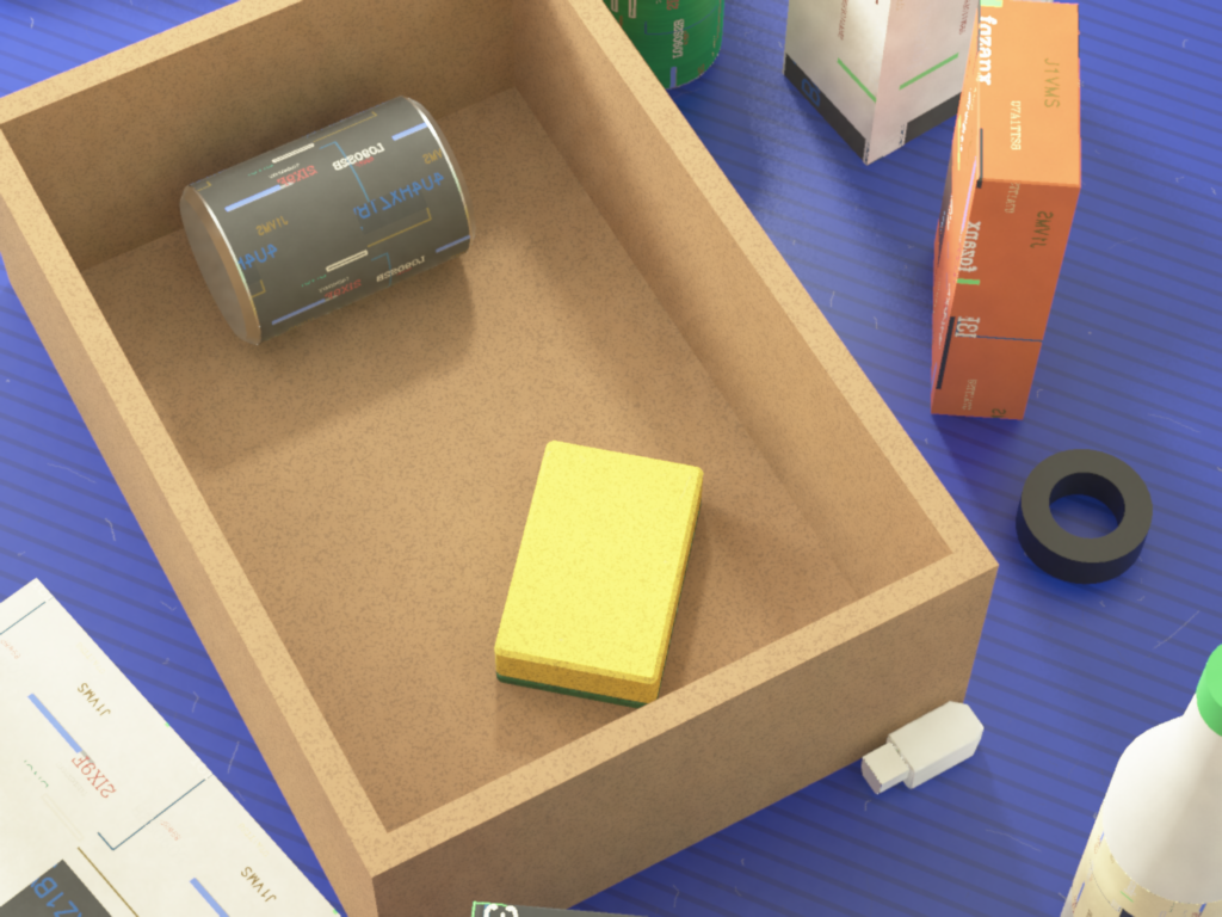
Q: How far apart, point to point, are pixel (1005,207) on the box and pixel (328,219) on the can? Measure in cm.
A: 28.8 centimetres
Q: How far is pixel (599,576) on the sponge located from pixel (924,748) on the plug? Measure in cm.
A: 14.8 centimetres
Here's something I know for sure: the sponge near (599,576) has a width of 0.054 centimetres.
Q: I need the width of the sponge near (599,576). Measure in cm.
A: I think there's been a mix-up: it looks like 6.8 centimetres, not 0.054 centimetres.
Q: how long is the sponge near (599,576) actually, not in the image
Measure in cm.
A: 10.5 centimetres
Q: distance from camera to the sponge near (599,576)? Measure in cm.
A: 115.7 centimetres
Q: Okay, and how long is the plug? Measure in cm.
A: 5.1 centimetres
